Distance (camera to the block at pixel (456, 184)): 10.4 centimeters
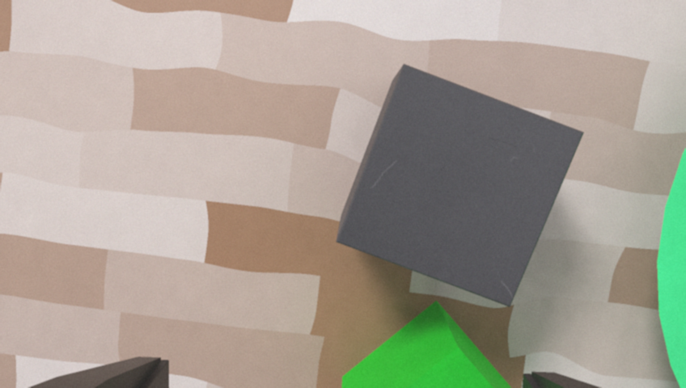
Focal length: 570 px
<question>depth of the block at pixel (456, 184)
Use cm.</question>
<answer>That's given as 10.4 centimeters.</answer>
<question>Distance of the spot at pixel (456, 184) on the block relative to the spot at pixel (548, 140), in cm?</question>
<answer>I get 1.8 centimeters.</answer>
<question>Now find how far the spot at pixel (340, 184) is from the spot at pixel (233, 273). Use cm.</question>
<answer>Straight line: 3.5 centimeters.</answer>
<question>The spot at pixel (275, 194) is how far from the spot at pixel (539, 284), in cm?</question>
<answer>6.9 centimeters</answer>
